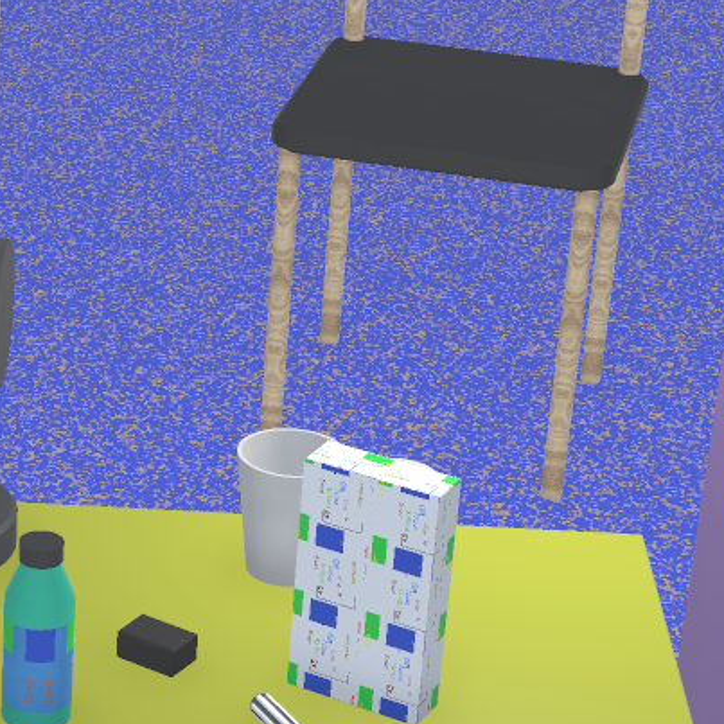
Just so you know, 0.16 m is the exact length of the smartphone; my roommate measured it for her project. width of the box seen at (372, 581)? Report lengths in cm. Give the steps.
Depth ~ 196.2 cm
Edge pixels: (296, 575), (447, 591)
Size in pixels = sqrt((447 - 296)**2 + (591 - 575)**2) = 152 px
Focal length ~ 2890 px
Real size = depth * size in pixels / focal length = 196.2 * 152 / 2890 = 10.3 cm
